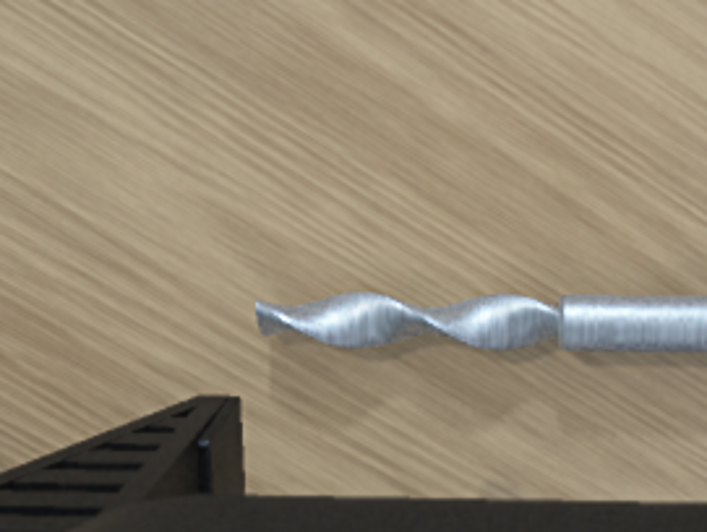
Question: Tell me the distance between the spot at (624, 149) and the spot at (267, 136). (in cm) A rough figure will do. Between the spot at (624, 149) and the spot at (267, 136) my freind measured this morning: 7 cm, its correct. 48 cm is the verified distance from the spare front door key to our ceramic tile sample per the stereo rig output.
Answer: I'll go with the given 7 cm.

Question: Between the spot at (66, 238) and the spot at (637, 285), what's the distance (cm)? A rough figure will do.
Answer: Straight line: 12 cm.

